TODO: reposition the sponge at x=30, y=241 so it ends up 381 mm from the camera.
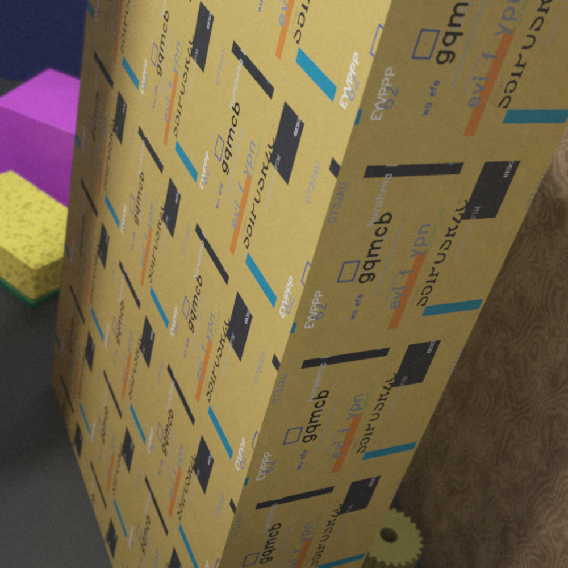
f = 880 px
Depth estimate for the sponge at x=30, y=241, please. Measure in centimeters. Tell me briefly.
50.1 cm.
